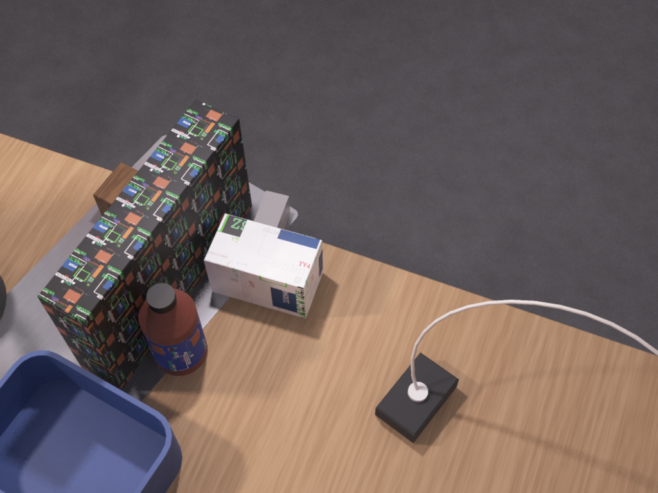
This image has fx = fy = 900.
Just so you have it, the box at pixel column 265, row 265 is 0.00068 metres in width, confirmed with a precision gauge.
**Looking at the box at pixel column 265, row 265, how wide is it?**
About 0.139 metres, going by the photo. Is 0.00068 metres a typo?

